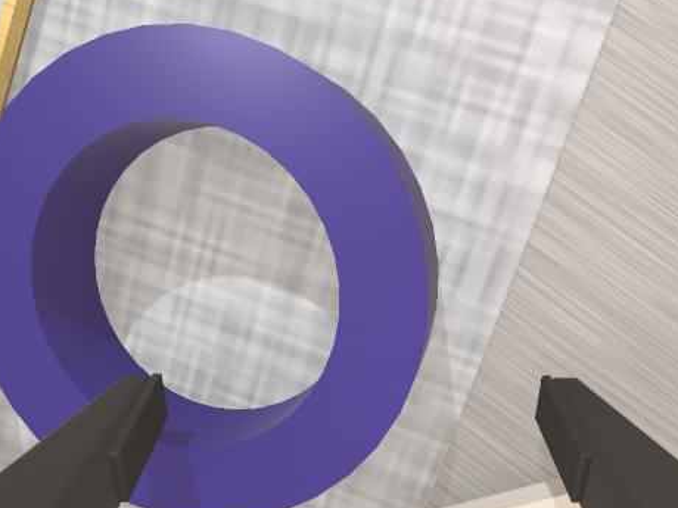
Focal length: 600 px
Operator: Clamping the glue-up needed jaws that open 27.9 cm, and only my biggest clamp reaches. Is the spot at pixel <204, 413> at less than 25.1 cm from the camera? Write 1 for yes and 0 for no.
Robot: 1
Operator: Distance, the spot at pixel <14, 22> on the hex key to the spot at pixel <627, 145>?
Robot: about 15.3 cm
